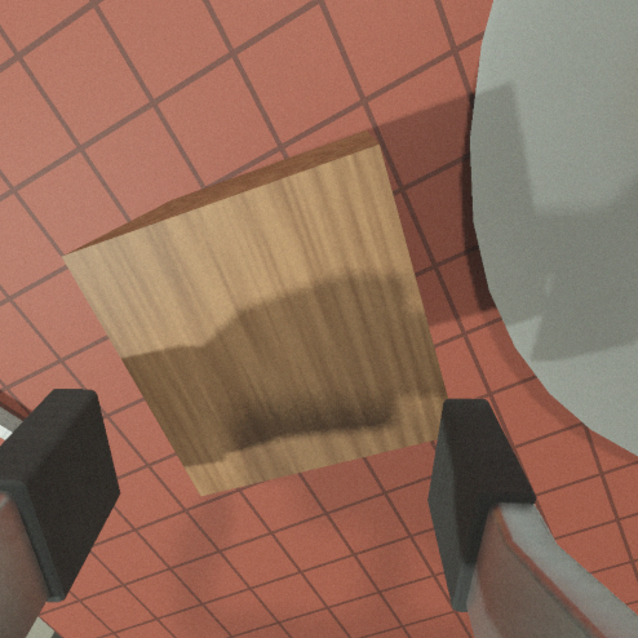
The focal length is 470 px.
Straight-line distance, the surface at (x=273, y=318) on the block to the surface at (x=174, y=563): 6.3 inches.
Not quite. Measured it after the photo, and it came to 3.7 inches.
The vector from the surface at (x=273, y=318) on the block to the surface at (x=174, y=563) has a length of 3.7 inches.
